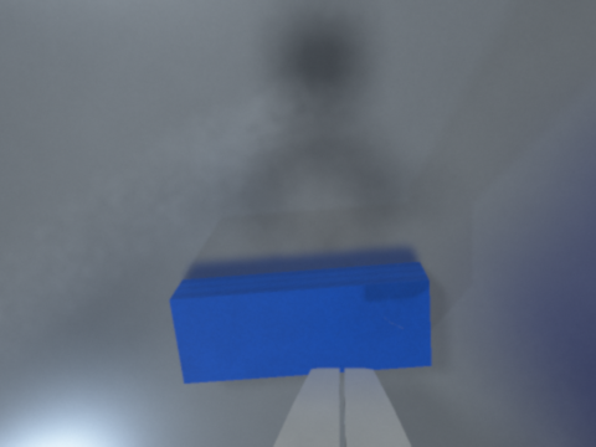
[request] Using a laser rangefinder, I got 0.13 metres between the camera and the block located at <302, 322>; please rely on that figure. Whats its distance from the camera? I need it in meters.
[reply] 0.13 metres, as you mentioned.
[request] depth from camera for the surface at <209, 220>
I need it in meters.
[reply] 0.137 metres.
